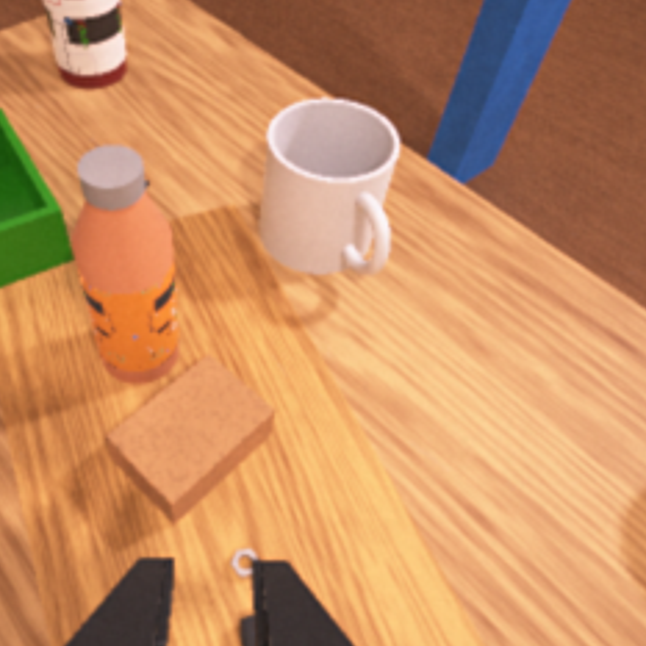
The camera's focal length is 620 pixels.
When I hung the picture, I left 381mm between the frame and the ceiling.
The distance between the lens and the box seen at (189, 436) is 324mm.
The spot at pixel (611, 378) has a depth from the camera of 438mm.
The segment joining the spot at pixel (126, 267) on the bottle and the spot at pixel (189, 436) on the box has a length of 98mm.
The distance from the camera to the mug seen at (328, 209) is 406mm.
